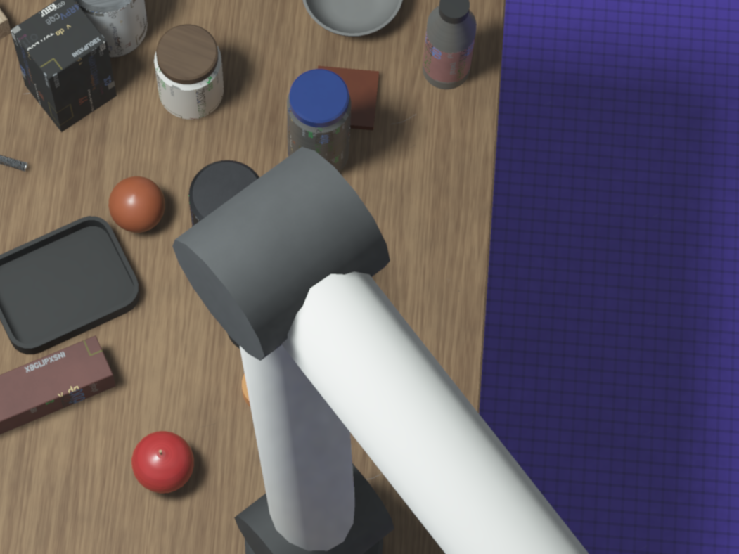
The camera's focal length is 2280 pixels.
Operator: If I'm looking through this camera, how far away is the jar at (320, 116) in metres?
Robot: 2.2 meters.
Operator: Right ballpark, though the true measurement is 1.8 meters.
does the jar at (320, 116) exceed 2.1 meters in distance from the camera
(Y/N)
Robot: N.
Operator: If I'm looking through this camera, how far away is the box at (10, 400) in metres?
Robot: 1.8 meters.
